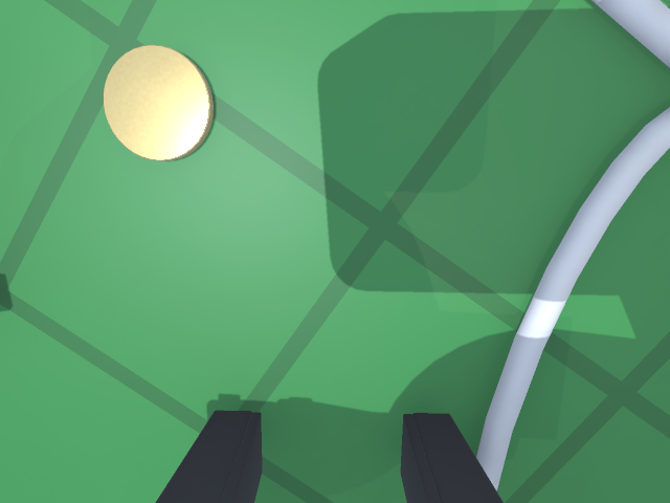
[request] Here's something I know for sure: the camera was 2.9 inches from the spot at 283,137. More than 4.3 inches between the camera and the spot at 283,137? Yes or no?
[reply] no
